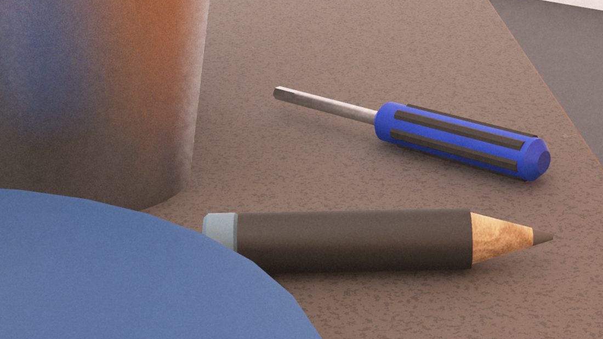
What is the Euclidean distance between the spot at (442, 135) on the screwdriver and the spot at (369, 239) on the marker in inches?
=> 3.4
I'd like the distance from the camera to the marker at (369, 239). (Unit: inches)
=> 12.8
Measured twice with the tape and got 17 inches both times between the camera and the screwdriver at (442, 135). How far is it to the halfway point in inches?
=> 8.5
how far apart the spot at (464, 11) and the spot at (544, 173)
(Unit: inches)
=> 8.6
